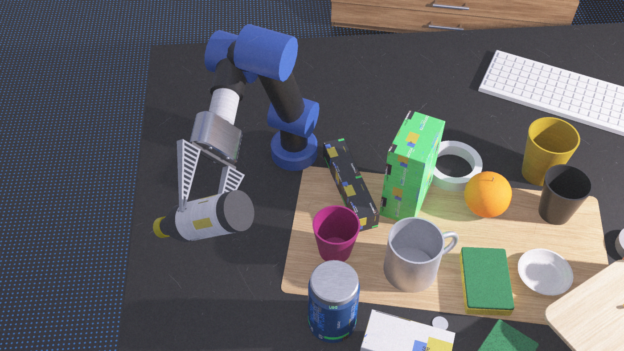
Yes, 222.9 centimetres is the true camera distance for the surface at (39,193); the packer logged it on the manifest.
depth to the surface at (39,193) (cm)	222.9
